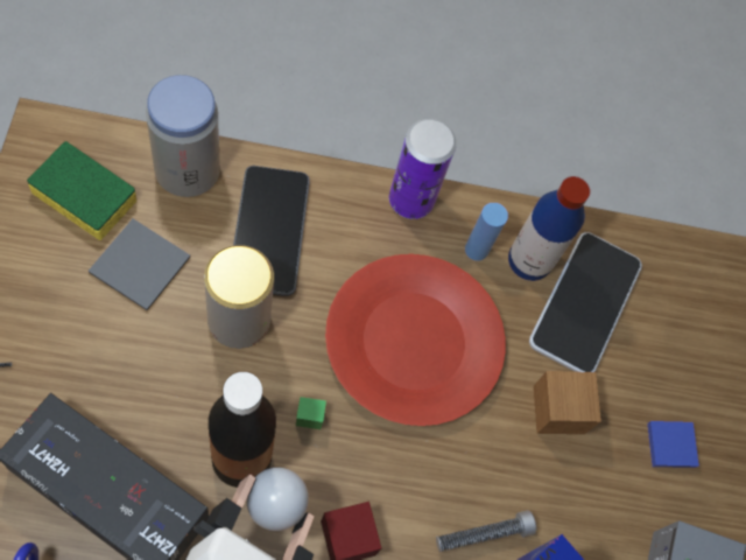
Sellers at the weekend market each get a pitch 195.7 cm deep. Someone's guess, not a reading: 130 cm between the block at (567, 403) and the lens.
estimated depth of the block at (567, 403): 102.4 cm
